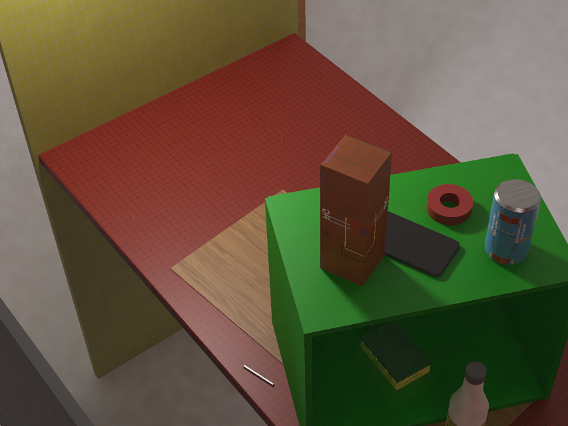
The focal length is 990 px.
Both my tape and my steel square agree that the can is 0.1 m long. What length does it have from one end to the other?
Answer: 0.1 m
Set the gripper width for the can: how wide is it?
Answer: 0.05 m
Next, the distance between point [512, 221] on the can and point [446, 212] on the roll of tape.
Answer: 0.11 m
